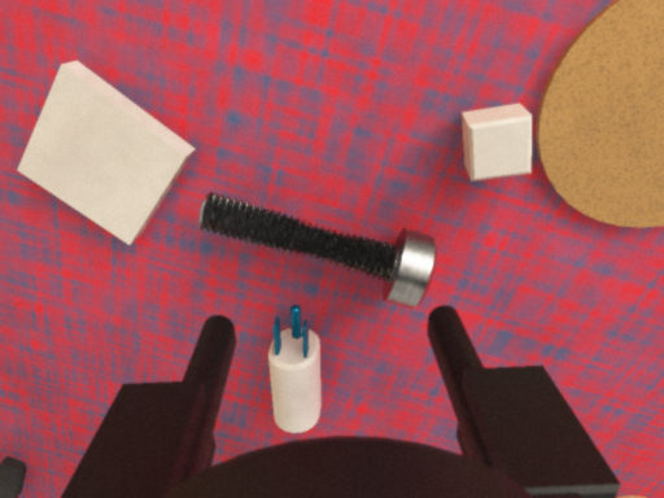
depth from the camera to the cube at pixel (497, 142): 150 mm.
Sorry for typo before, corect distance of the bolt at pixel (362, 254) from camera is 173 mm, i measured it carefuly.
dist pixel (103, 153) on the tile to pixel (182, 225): 41 mm.
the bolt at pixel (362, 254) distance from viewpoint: 173 mm.
